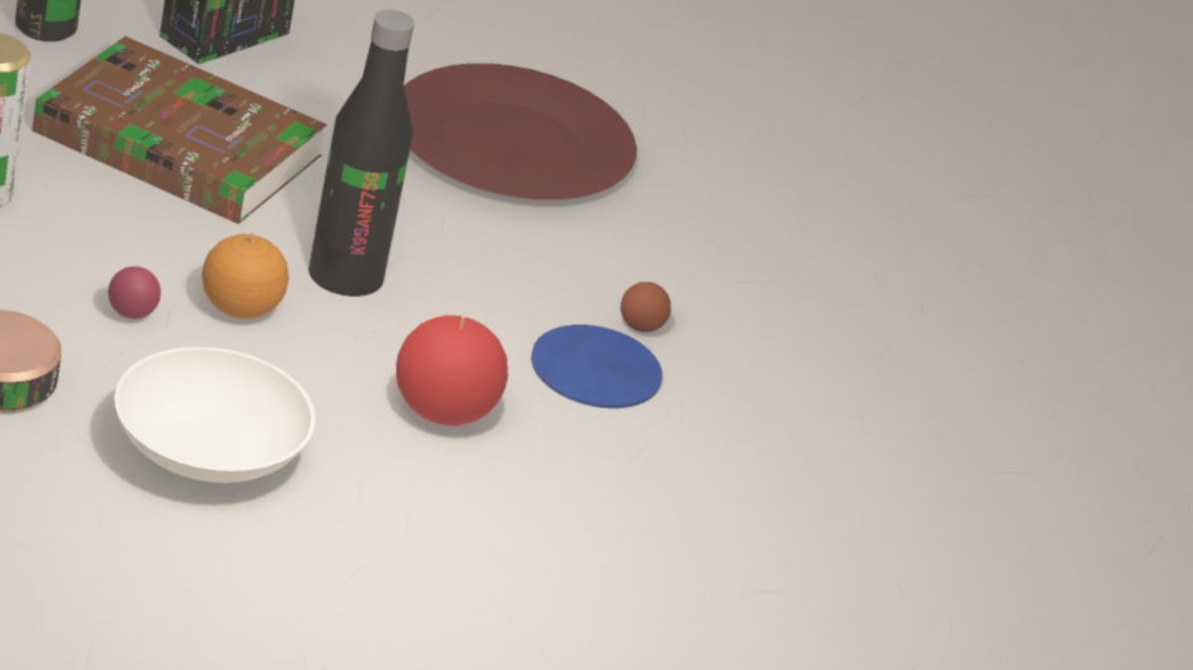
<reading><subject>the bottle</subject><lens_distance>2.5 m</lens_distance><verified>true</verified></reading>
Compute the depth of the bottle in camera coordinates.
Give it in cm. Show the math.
Depth ≈ 250.0 cm (given)
No estimate is needed, so the answer is 250.0 cm.
